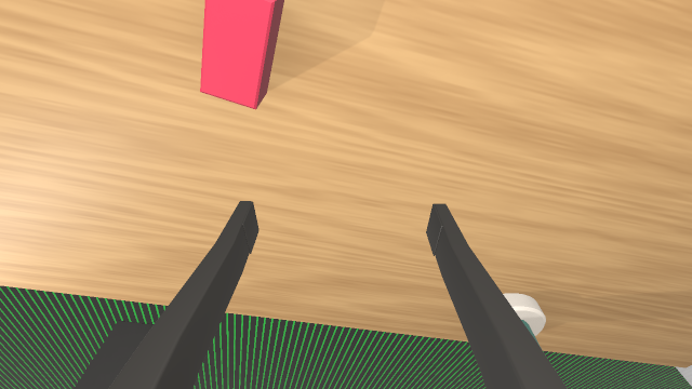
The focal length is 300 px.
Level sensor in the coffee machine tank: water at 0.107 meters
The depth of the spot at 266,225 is 0.279 meters.
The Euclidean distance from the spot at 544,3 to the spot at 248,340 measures 2.376 meters.
